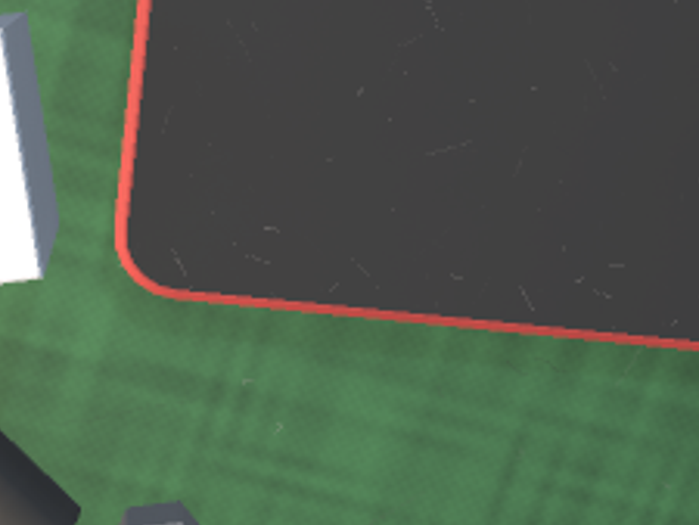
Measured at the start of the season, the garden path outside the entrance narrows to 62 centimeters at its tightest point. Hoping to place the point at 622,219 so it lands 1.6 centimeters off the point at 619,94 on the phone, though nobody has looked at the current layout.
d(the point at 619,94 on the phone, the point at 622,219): 2 centimeters
